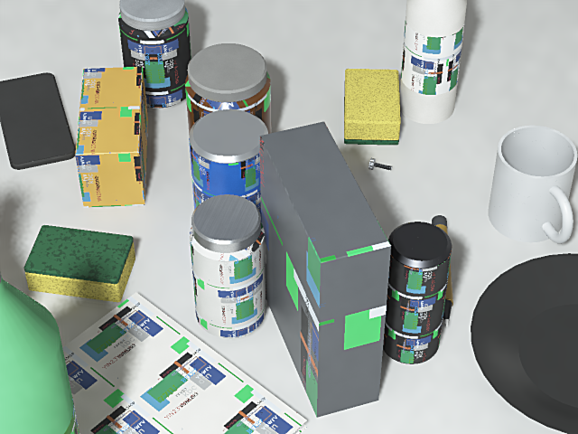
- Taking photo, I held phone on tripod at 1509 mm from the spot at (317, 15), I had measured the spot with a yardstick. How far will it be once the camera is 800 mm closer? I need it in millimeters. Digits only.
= 709
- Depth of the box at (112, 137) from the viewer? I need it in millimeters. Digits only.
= 1252
